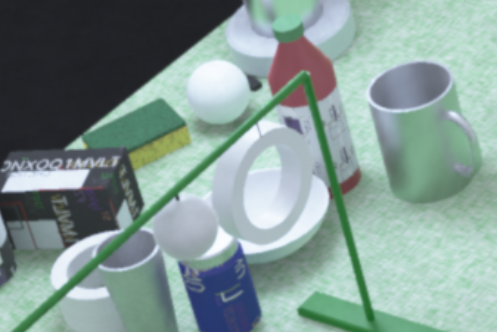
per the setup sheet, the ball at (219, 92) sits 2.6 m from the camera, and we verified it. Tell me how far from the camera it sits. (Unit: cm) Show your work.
Depth ≈ 260.0 cm (your figure)
No estimate is needed, so the answer is 260.0 cm.
